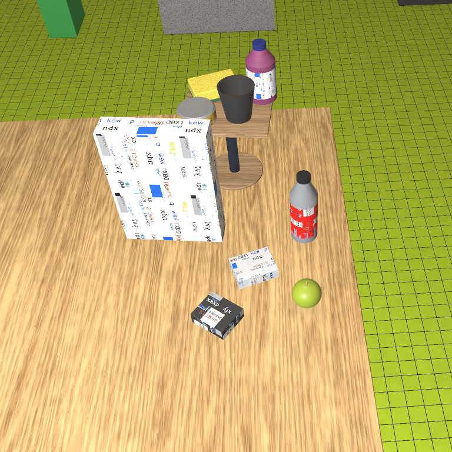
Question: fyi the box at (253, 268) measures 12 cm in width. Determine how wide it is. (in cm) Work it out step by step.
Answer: Actual size = 12.0 cm, as given
There's nothing to calculate: the width is 12.0 cm.
